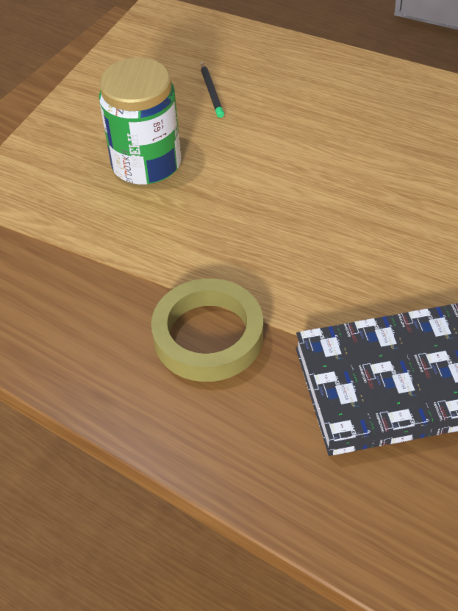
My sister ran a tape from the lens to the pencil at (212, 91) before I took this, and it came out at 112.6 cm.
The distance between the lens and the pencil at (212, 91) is 112.6 cm.
